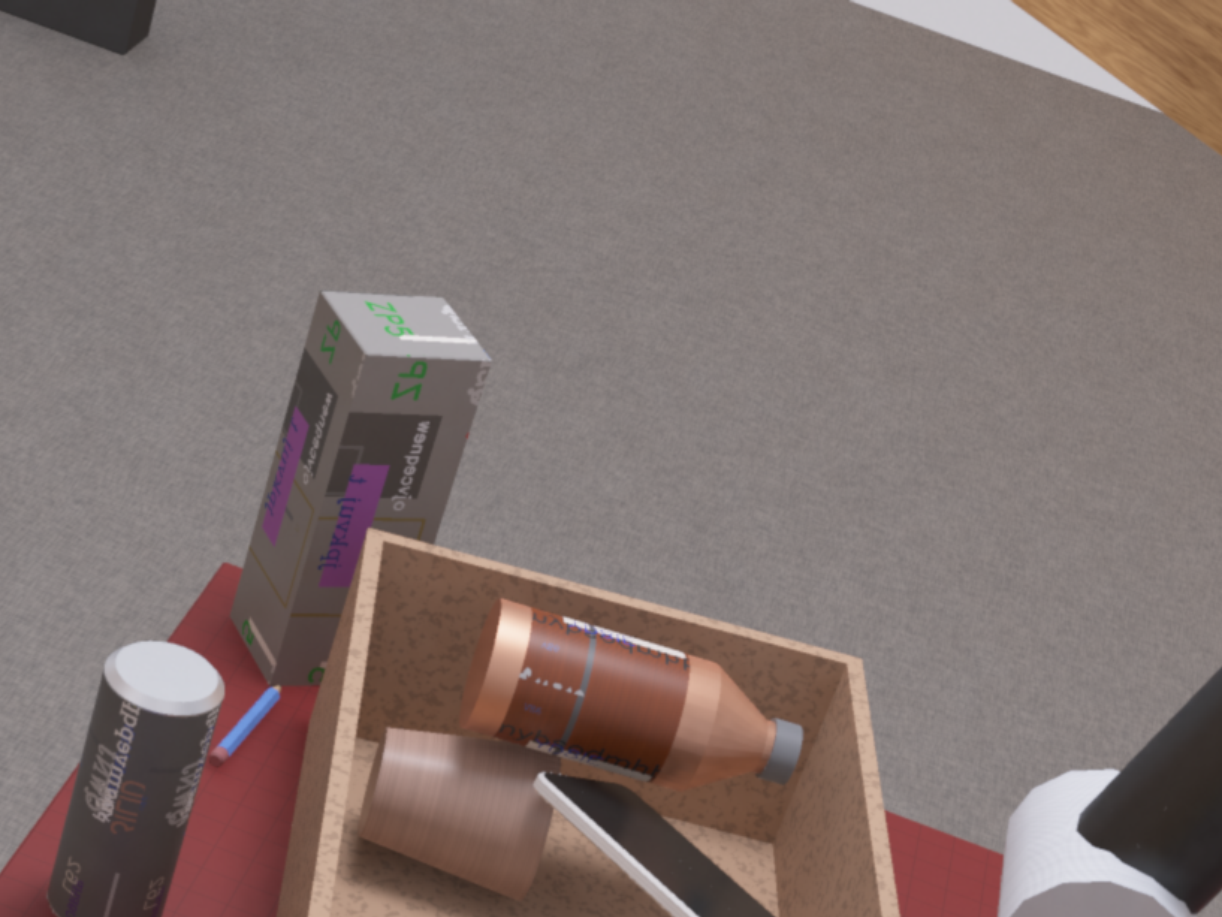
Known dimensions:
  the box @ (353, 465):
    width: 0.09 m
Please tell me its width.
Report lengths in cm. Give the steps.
True size ~ 9.0 cm, as given
Answer: 9.0 cm
